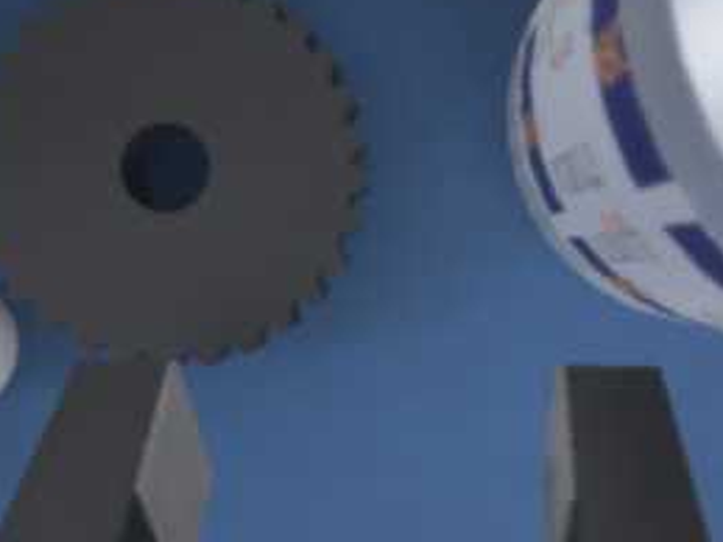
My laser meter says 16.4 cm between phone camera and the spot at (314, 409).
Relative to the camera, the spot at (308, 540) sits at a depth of 16.4 cm.
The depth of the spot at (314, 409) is 16.4 cm.
